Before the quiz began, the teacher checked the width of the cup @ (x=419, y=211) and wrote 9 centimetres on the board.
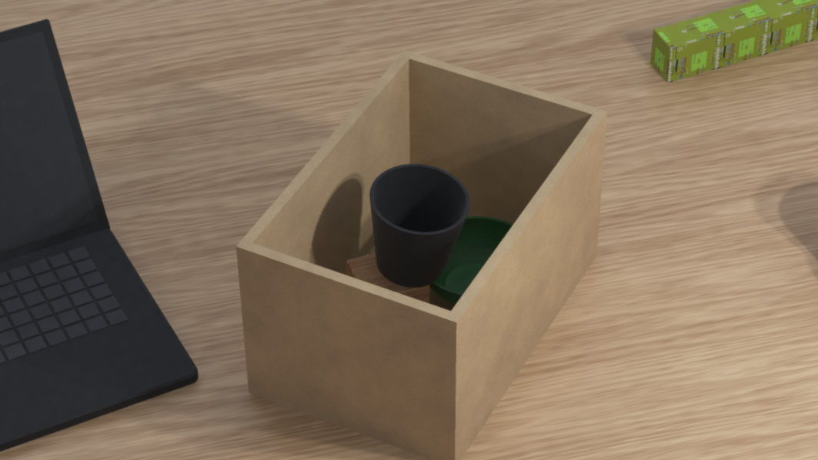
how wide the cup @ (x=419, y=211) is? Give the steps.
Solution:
Physical size ≈ 9.0 cm, as given
There's nothing to calculate: the width is 9.0 cm.
